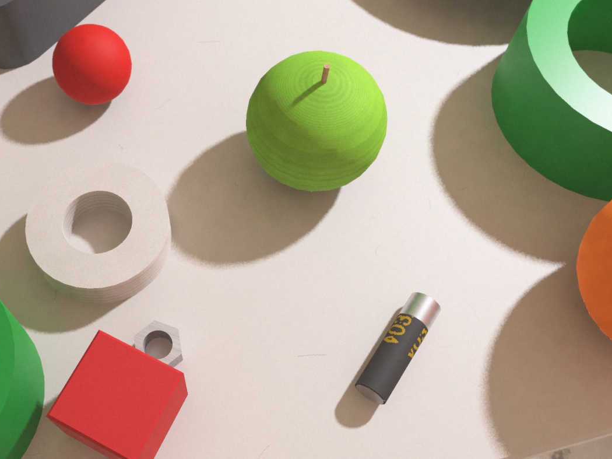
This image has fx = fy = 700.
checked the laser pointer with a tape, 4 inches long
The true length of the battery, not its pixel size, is 2 inches.
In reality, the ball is 1.5 inches wide.
